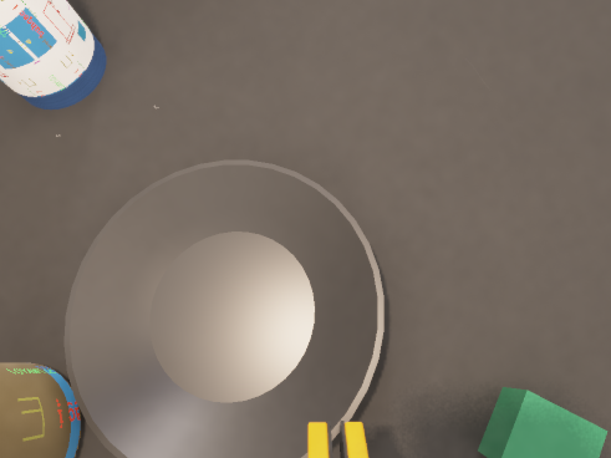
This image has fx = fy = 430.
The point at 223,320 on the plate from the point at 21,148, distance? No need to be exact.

~19 centimetres.

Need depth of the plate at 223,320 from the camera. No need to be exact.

~23 centimetres.

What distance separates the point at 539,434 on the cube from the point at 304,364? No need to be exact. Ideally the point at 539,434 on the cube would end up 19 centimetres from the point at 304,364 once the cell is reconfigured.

~11 centimetres.

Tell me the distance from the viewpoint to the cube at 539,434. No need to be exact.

~17 centimetres.

